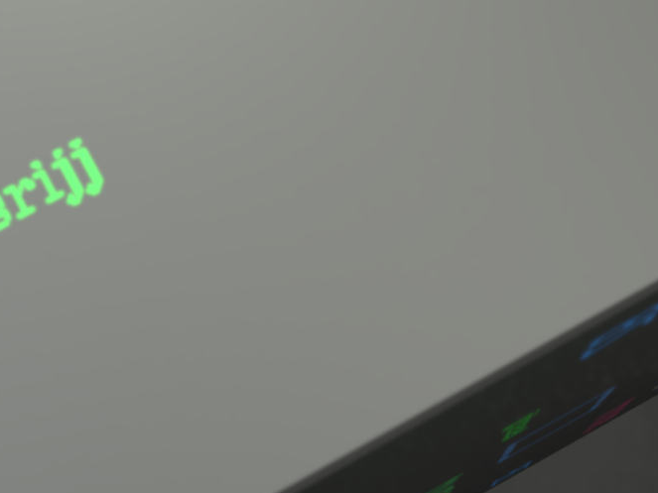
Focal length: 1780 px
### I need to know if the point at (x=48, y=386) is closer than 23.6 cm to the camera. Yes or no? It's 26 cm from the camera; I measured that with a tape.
No.

